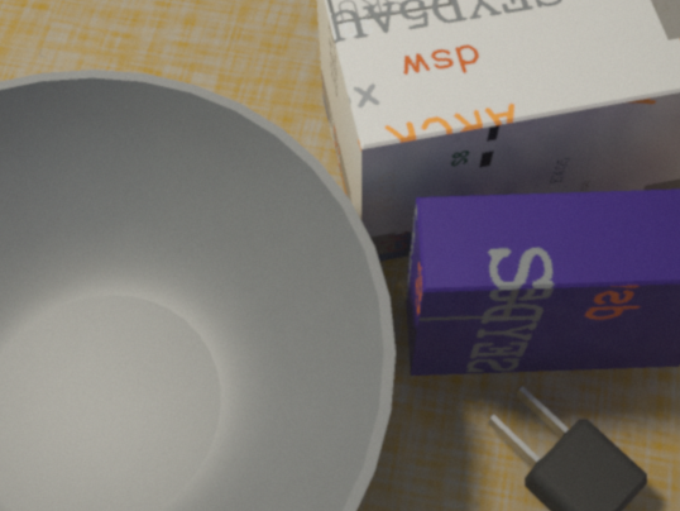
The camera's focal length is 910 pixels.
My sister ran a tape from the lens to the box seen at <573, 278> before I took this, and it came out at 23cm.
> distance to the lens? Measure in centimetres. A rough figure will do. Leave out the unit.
23
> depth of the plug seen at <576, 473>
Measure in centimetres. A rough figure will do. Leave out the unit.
26
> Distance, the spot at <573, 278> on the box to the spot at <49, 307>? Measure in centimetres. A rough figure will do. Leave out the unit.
17
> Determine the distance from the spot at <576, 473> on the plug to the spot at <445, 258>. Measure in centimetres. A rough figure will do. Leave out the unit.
8
